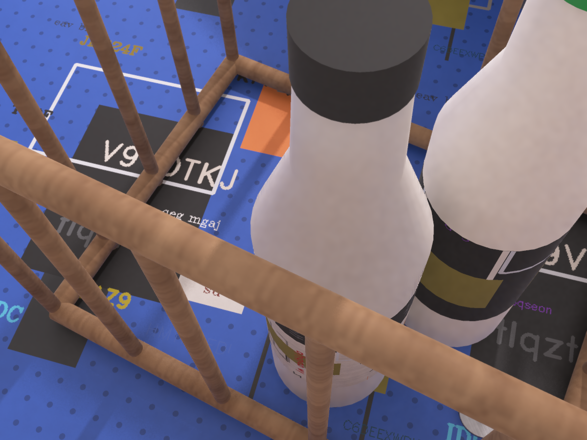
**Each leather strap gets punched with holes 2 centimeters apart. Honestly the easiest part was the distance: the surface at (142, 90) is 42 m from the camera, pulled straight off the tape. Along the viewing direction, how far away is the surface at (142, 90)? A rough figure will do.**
That 42 m doesn't fit this picture. I'd estimate 42 centimeters.

